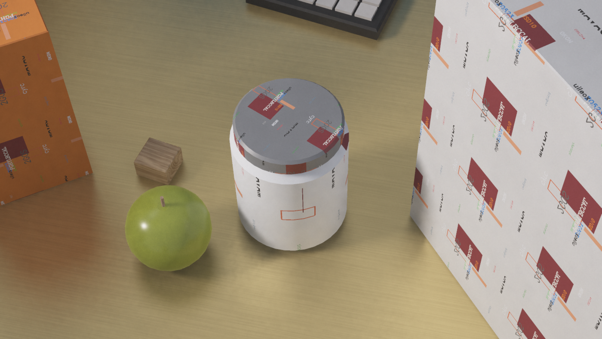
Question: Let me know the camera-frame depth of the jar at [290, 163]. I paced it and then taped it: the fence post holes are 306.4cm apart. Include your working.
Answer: Real size ~ 8.2 cm
Opposite edges: (232, 164), (348, 164)
Size in the image = 348 - 232 = 116 px
Focal length ~ 990 px
Distance = focal length * real size / size in the image = 990 * 8.2 / 116 = 70.0 cm
